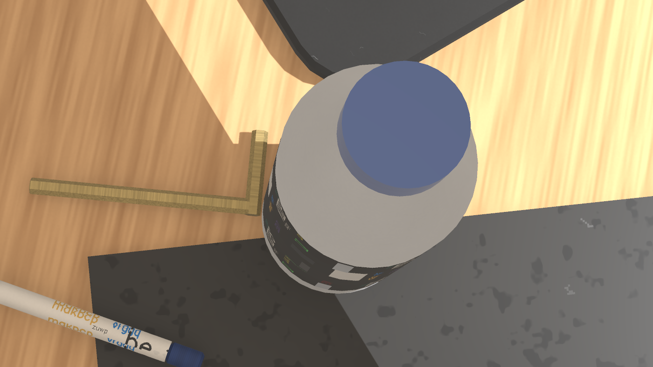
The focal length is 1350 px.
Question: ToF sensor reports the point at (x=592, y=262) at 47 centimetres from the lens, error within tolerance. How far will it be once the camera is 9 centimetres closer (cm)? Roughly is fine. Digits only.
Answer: 38

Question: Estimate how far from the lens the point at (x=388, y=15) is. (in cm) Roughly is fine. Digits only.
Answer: 47

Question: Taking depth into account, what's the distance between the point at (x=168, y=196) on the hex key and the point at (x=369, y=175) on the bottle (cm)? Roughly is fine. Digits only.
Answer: 17

